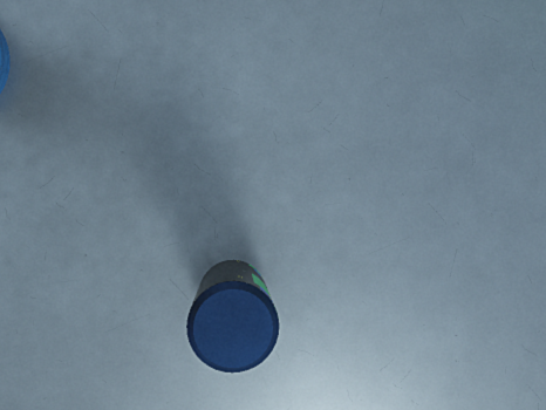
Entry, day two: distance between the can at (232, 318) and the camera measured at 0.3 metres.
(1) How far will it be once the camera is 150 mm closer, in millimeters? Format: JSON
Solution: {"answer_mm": 150}
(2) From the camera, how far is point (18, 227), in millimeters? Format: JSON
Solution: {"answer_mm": 414}
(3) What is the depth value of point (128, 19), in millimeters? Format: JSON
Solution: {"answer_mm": 420}
